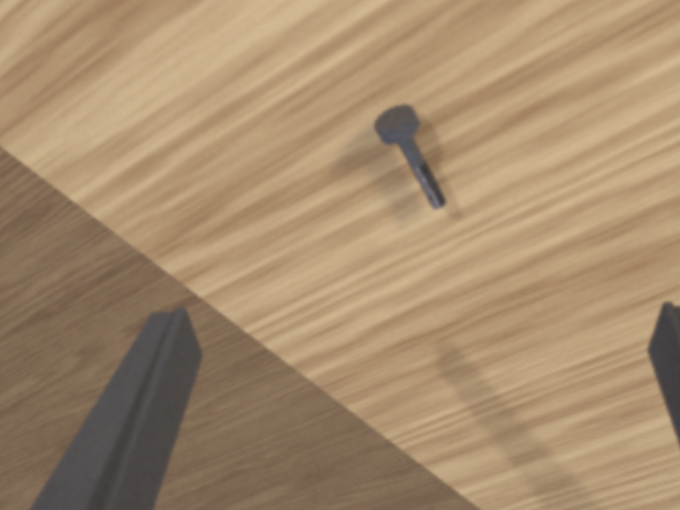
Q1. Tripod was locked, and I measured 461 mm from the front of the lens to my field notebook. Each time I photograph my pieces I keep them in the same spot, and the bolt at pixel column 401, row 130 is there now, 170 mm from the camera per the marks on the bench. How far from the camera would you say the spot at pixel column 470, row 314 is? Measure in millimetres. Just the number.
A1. 237

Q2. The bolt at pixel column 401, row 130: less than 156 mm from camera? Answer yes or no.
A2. no

